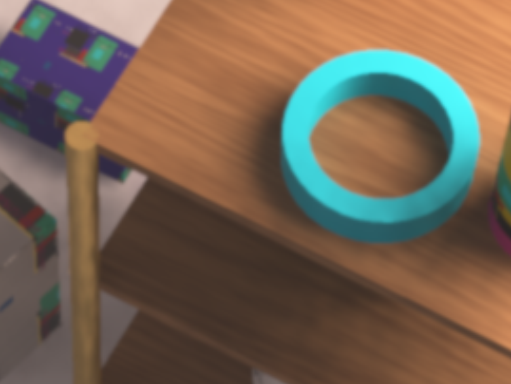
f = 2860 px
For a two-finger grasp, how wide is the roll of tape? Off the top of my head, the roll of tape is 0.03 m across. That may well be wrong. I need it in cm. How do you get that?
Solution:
Depth: about 148.9 cm
Edge pixels: (282, 146), (477, 146)
Size in pixels = 477 - 282 = 195 px
True size = depth * size in pixels / focal length = 148.9 * 195 / 2860 = 10.2 cm
